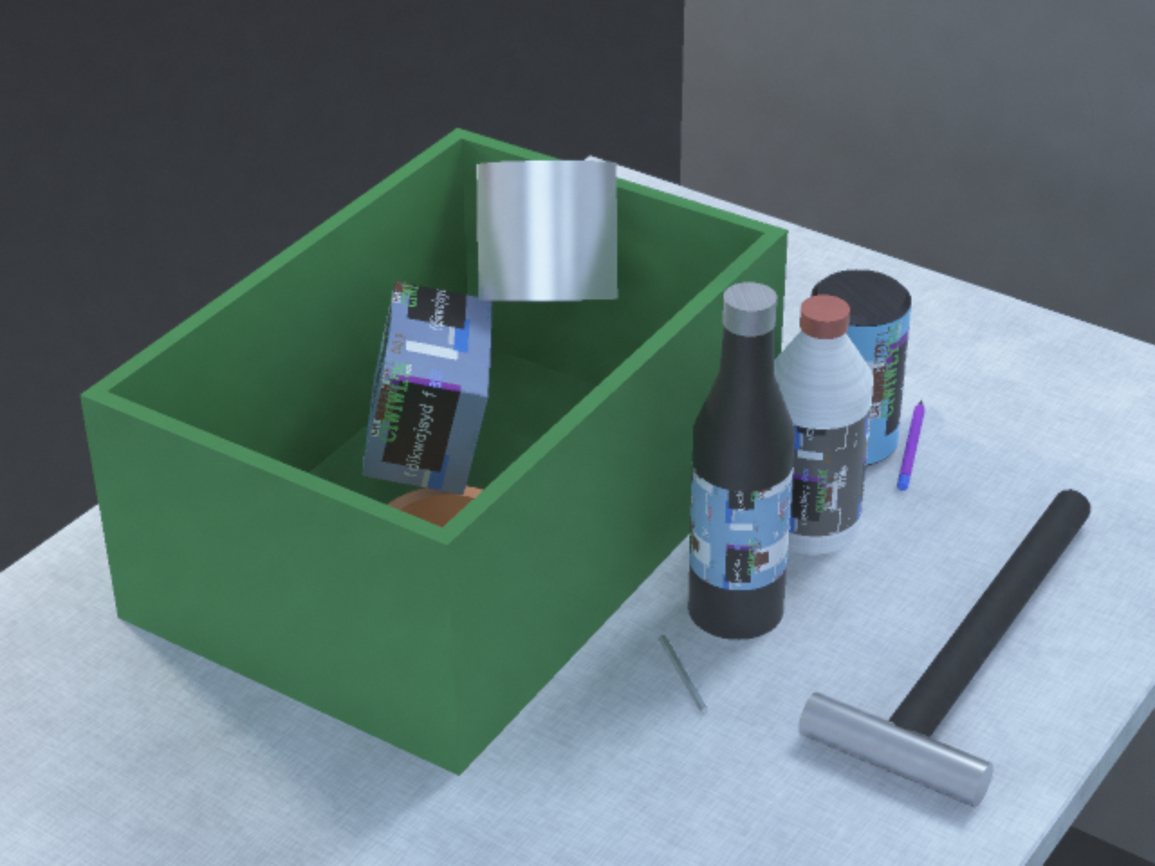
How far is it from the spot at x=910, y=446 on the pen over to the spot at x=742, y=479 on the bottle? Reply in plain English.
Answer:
Somewhere around 0.26 meters.
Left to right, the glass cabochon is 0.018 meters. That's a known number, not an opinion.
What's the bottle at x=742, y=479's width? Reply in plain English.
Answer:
Roughly 0.06 meters.
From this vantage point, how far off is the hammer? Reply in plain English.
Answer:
Looks like 1.3 meters.
